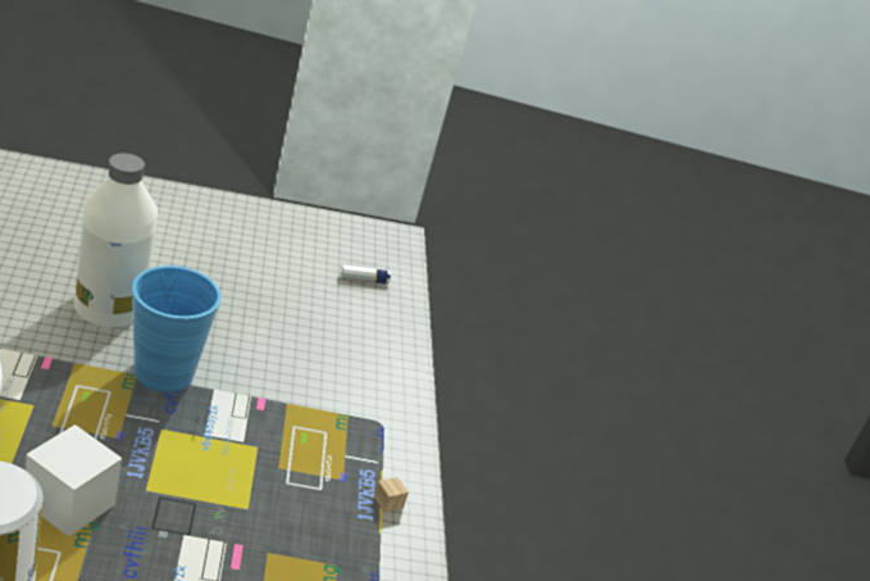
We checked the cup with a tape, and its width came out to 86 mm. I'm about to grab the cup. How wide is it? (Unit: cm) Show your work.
True size = 8.6 cm, as given
So the width is 8.6 cm.
